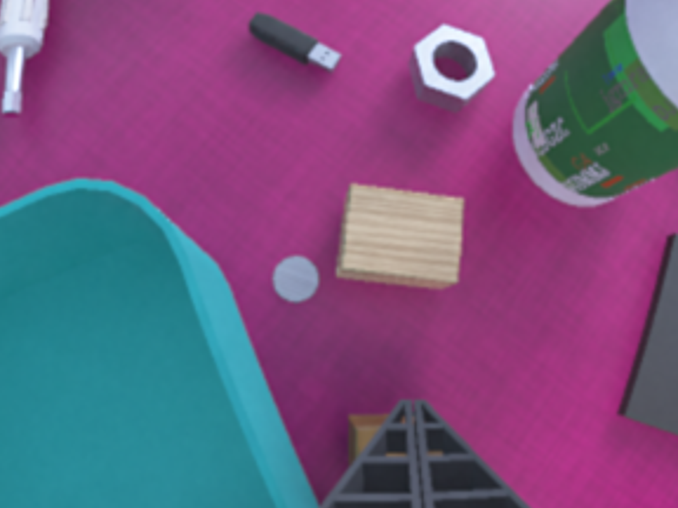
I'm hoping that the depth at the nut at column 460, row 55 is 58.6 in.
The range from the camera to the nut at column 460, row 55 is 9.7 in.
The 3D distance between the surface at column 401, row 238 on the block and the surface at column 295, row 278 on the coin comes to 1.9 in.
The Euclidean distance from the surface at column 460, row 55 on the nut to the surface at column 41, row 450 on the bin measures 10 in.
